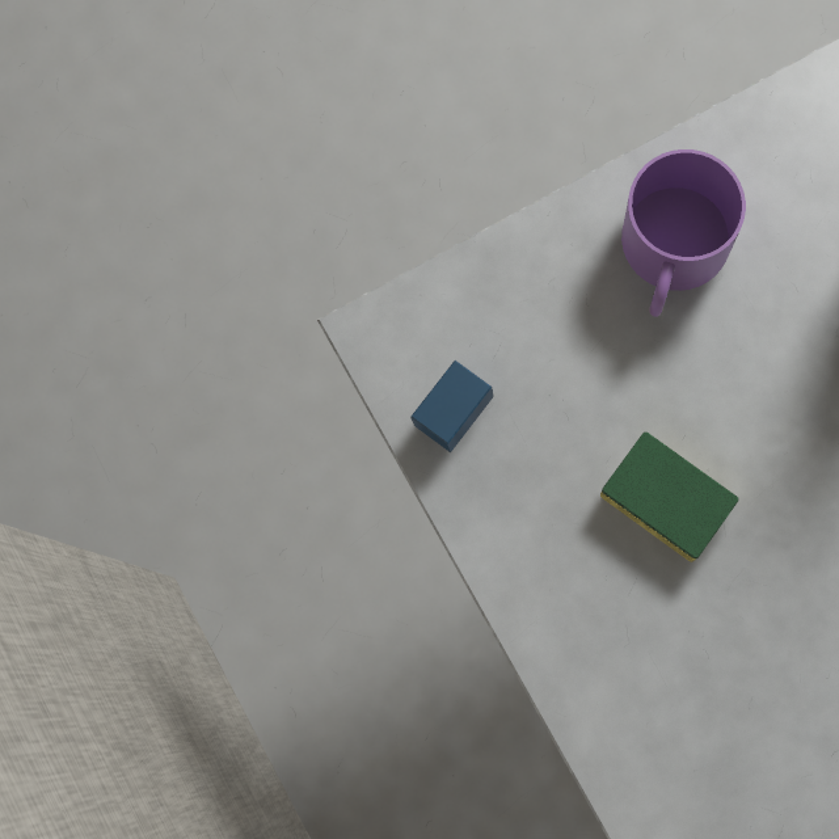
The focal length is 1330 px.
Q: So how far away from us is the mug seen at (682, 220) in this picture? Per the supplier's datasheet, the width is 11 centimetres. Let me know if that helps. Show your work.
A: Physical size ≈ 11.0 cm (given)
Edges: (626, 257), (738, 180)
Size in pixels = √((738 - 626)² + (257 - 180)²) = 136 px
Depth = focal length × physical size / size in pixels = 1330 × 11.0 / 136 = 107.6 cm
